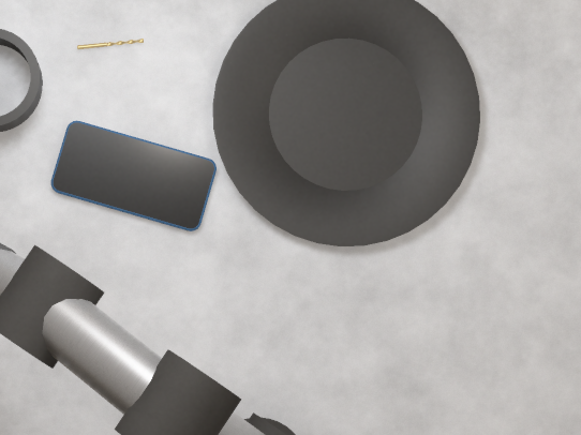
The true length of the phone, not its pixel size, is 15 cm.
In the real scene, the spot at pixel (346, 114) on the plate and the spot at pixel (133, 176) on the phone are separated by 21 cm, point to point.
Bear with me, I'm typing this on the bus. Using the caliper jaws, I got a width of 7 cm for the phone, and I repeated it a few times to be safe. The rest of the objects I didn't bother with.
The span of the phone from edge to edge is 7 cm.
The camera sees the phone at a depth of 219 cm.
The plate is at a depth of 221 cm.
